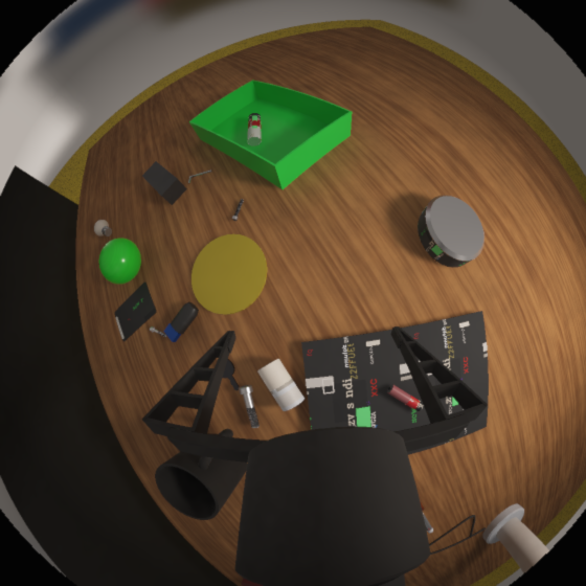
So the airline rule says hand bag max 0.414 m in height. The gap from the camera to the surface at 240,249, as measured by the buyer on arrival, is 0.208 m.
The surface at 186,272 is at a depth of 0.216 m.
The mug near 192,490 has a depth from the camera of 0.136 m.
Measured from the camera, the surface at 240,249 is 0.208 m away.
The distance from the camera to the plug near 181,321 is 0.193 m.
